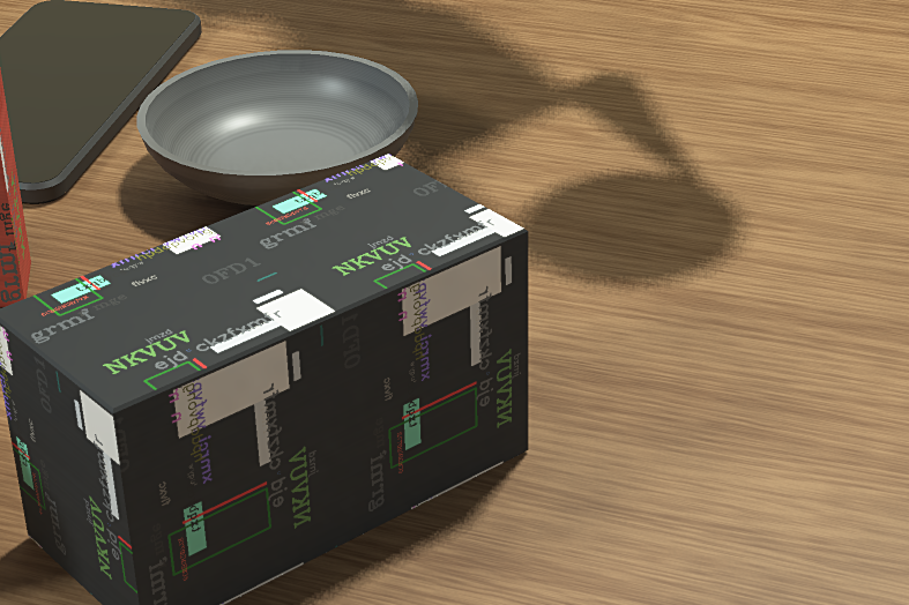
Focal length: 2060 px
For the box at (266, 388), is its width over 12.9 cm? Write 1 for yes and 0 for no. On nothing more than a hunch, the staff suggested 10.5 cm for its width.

0

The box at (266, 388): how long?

Roughly 14.5 cm.

